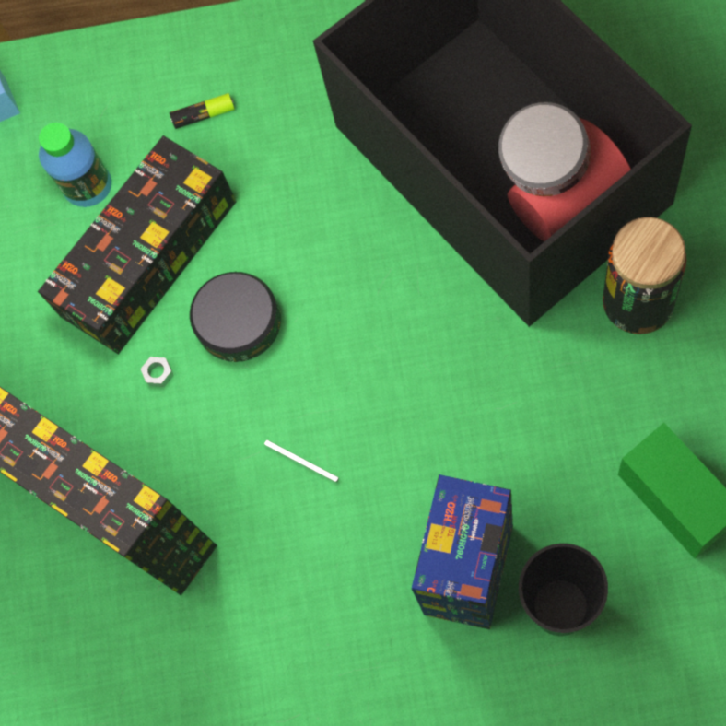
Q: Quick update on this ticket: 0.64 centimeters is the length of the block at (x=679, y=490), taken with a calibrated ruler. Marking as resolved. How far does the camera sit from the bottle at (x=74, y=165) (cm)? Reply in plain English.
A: About 138 centimeters from the camera.
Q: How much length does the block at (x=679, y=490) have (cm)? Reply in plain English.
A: 0.64 centimeters can't be right. It looks like about 11 centimeters.
